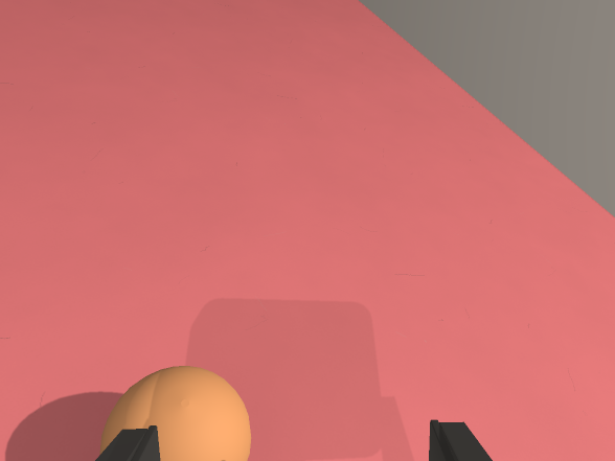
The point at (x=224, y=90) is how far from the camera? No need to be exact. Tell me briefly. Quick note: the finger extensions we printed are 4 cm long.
The point at (x=224, y=90) sits 37 cm from the camera.
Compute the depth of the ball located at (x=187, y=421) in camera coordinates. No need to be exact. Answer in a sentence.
The ball located at (x=187, y=421) is at a depth of 13 cm.
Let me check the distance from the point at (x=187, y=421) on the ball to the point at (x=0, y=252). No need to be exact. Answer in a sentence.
Between the point at (x=187, y=421) on the ball and the point at (x=0, y=252), the distance is 13 cm.
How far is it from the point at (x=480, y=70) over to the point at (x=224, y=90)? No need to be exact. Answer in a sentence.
As the crow flies, the point at (x=480, y=70) to the point at (x=224, y=90) is 45 cm.
